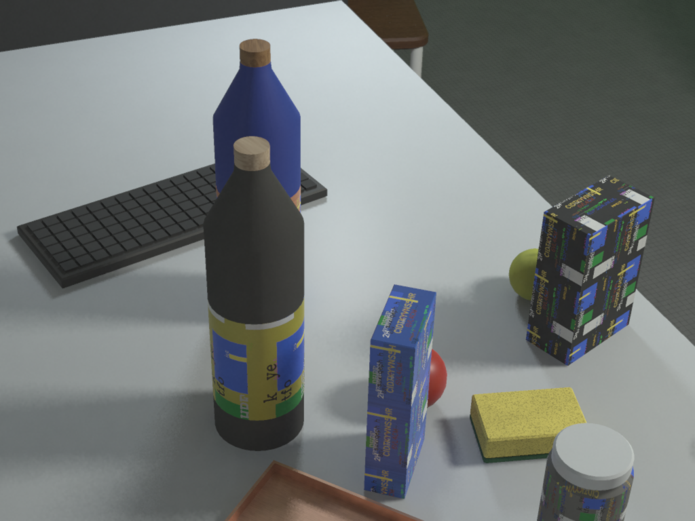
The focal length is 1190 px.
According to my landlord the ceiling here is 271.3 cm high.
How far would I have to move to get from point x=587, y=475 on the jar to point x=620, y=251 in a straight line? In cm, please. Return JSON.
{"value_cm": 35.2}
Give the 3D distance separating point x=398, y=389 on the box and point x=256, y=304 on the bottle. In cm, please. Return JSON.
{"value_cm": 14.4}
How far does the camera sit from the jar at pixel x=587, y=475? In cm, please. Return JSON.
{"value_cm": 92}
